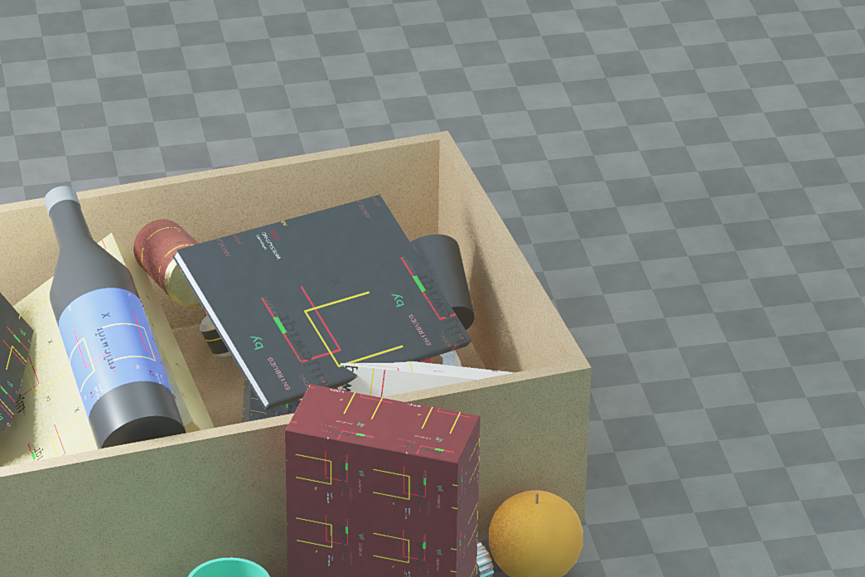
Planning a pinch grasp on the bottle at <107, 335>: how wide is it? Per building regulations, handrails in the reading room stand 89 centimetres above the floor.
8 centimetres.

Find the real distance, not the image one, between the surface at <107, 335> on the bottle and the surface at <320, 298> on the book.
22 centimetres.

